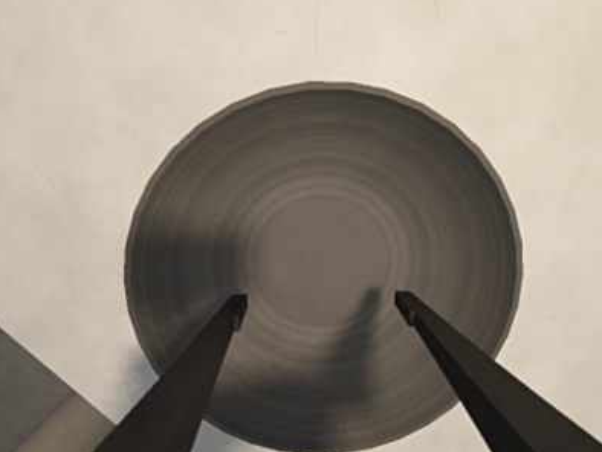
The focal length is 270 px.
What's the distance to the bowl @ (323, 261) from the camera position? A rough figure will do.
About 7 inches

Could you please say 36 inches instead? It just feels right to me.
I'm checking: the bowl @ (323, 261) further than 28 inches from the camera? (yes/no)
No

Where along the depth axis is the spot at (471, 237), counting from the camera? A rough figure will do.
About 5 inches

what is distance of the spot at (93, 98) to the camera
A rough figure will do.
About 6 inches

